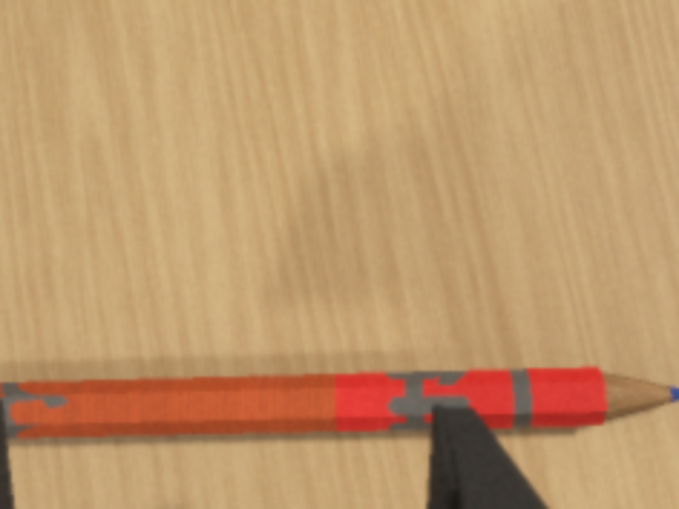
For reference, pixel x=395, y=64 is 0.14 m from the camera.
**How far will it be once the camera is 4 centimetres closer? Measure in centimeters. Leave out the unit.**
10

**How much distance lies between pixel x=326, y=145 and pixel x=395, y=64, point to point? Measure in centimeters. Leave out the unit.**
1.4

